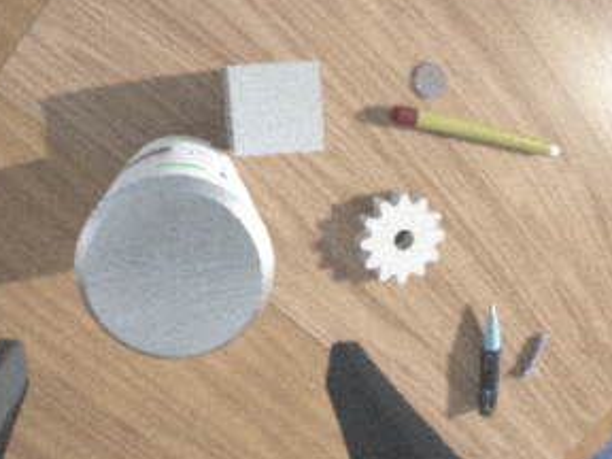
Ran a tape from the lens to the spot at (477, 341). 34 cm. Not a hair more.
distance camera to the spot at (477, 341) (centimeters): 34
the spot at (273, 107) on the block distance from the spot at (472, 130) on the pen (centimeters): 13
